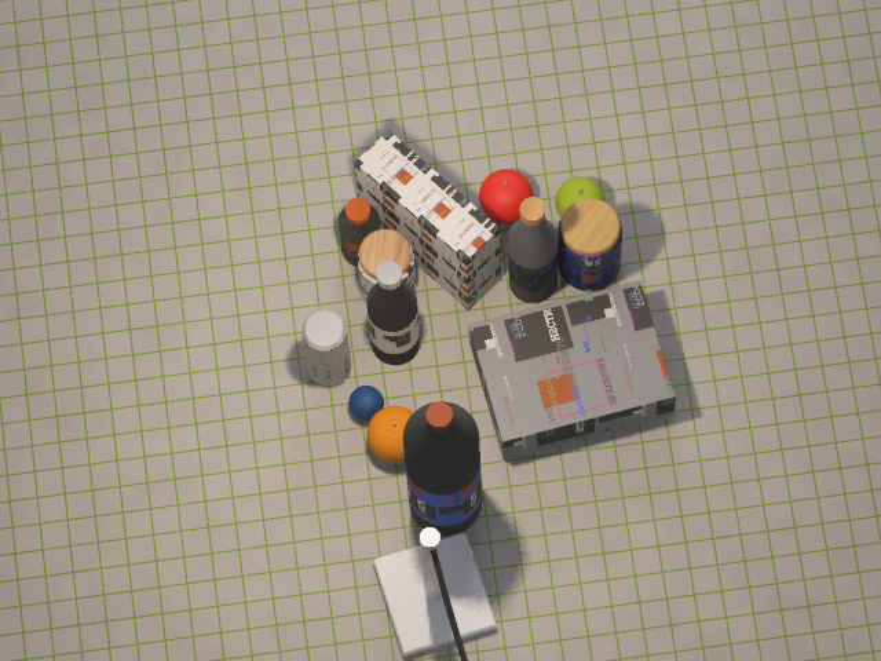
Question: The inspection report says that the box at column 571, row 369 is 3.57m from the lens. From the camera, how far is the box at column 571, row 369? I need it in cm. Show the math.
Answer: Depth = 357.0 cm (as stated)
No estimate is needed, so the answer is 357.0 cm.
